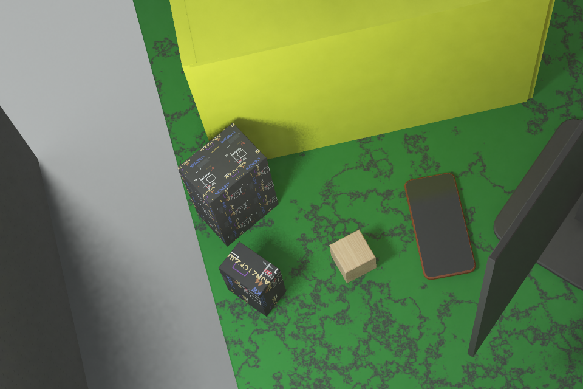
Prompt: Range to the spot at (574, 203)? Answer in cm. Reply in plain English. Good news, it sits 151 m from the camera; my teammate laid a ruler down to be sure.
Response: Roughly 151 centimeters. The 151 m figure must have the wrong number or unit.

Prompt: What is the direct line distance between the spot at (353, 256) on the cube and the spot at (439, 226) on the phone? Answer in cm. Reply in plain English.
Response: They're about 14 centimeters apart.

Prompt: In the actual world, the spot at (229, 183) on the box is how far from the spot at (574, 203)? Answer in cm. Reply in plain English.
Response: Approximately 45 centimeters.

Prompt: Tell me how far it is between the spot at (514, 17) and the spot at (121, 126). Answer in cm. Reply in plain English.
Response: About 122 centimeters, straight-line.

